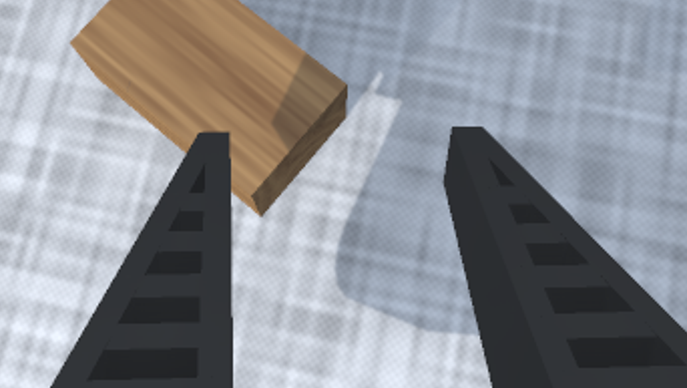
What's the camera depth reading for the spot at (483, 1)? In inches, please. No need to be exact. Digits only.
7
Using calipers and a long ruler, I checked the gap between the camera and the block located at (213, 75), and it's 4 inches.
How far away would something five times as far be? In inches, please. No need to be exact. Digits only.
20
